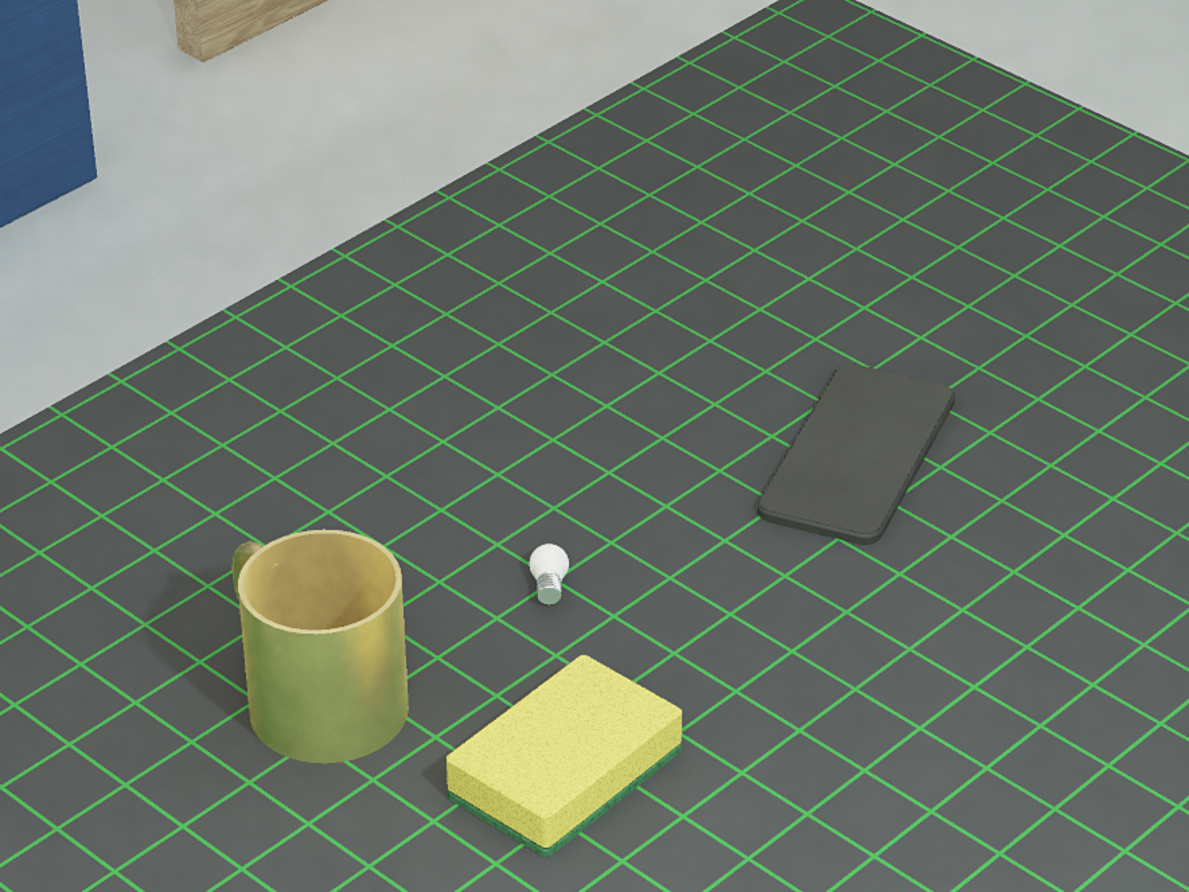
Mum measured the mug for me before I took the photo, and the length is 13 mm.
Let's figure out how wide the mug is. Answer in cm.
Roughly 9 centimetres
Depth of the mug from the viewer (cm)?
Roughly 189 centimetres
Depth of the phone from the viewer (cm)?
Roughly 213 centimetres
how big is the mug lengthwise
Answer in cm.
That 13 mm doesn't fit this picture. I'd estimate 13 centimetres.
